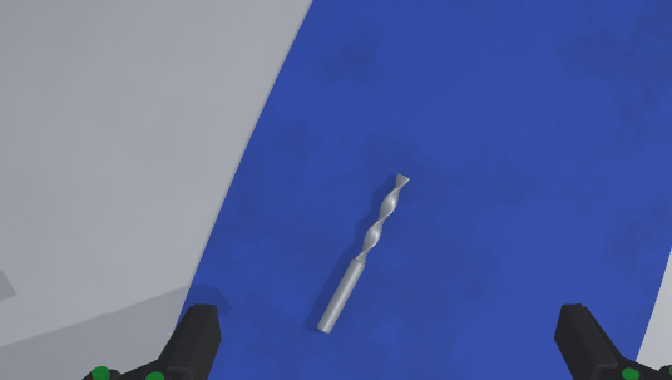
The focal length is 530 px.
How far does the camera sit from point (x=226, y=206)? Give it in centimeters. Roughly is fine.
about 25 centimetres

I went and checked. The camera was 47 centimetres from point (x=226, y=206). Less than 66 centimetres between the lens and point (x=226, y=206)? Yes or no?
yes

